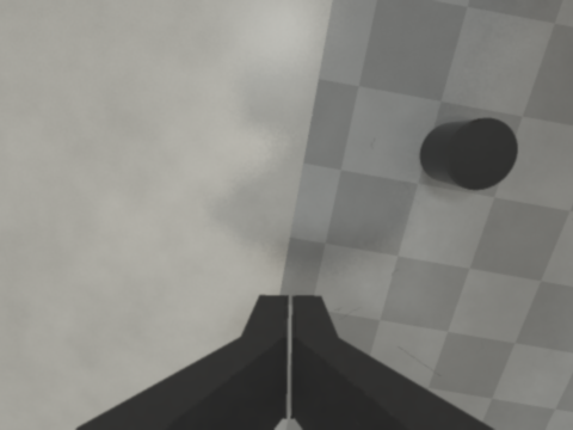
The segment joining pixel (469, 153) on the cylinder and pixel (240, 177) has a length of 4.2 inches.
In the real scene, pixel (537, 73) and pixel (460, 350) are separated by 6 inches, point to point.
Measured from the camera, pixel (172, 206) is 6.4 inches away.
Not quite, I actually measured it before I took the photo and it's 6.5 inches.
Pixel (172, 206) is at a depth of 6.5 inches.
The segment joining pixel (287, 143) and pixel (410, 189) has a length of 2.7 inches.
